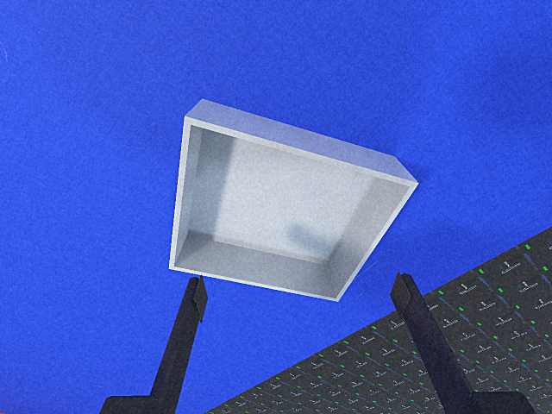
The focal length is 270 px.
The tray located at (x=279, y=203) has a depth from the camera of 0.22 m.
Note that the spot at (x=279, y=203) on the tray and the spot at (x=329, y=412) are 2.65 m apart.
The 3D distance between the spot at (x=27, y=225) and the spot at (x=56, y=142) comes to 0.09 m.
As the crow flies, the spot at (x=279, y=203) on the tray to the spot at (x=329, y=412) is 2.65 m.
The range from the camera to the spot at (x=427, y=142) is 0.18 m.
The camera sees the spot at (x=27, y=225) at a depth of 0.22 m.
